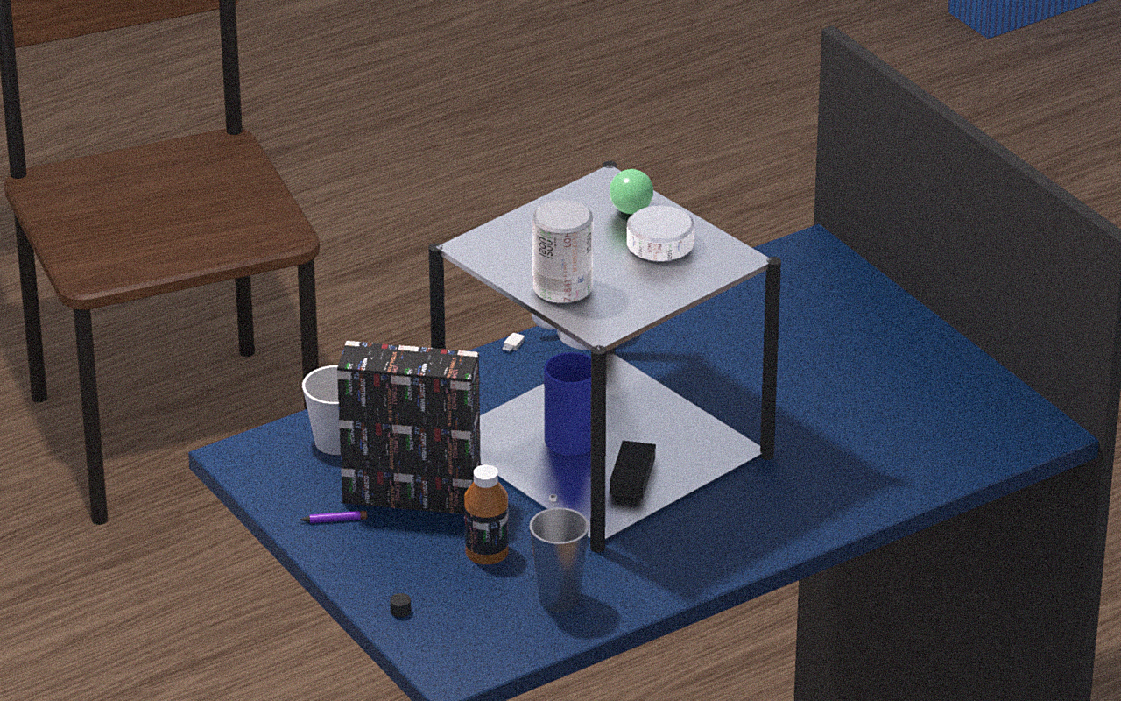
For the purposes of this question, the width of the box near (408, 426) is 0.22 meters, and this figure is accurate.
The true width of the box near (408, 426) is 0.22 meters.
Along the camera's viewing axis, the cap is 5.91 meters out.
